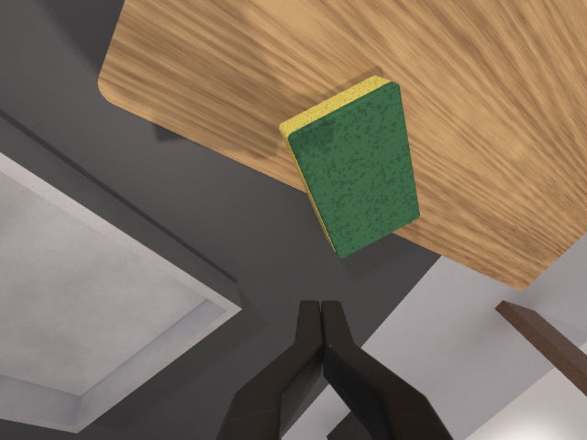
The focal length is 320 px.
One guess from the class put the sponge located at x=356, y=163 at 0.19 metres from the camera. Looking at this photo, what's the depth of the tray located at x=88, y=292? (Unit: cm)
21.3
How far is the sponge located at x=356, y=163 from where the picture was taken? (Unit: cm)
19.3
